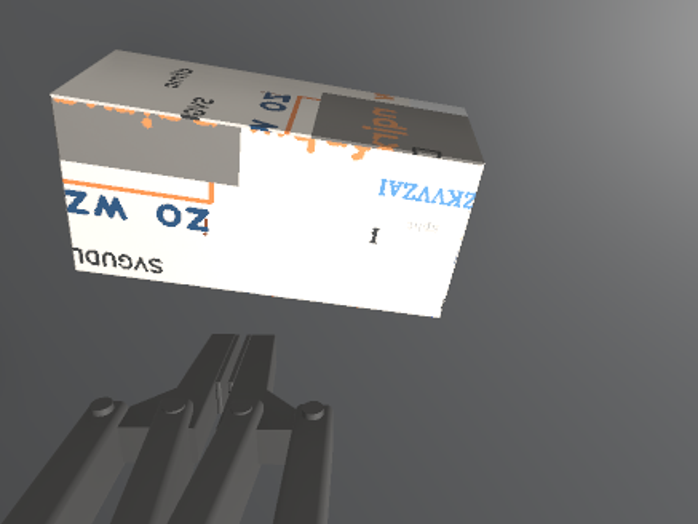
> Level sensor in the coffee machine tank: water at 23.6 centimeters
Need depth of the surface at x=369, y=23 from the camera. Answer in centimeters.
~23.1 cm
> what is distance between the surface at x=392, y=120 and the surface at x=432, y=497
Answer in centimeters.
~29.3 cm
